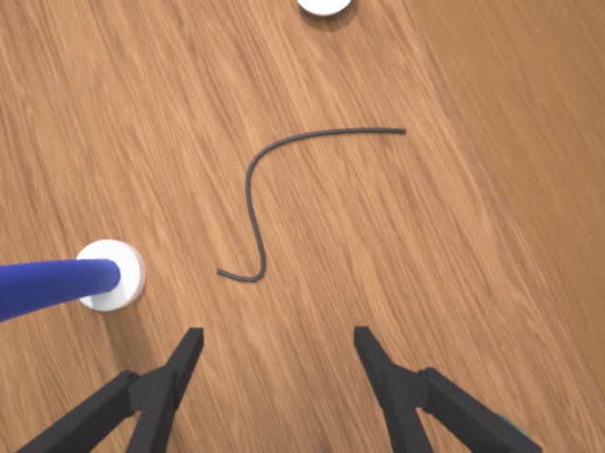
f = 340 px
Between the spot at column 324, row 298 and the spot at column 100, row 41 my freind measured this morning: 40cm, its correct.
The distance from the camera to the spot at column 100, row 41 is 39cm.
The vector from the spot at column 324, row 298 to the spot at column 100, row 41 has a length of 40cm.
